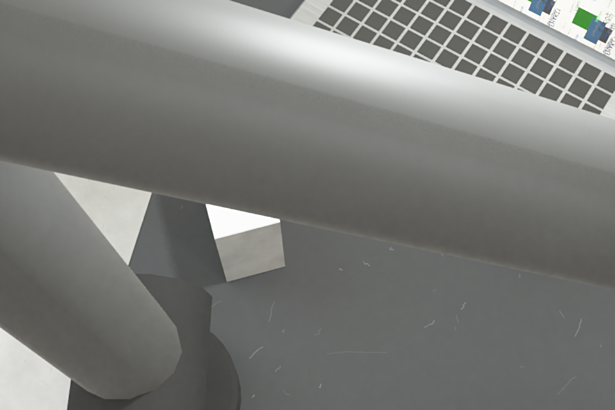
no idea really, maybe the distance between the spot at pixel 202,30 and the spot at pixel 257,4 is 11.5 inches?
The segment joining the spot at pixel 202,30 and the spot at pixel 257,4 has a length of 24.6 inches.
